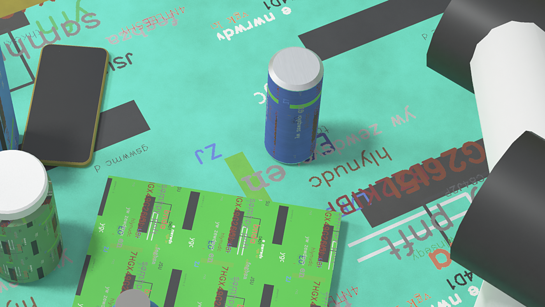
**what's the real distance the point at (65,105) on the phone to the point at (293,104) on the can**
~26 cm.

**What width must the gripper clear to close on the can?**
~5 cm.

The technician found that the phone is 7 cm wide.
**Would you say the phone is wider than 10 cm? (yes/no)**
No.

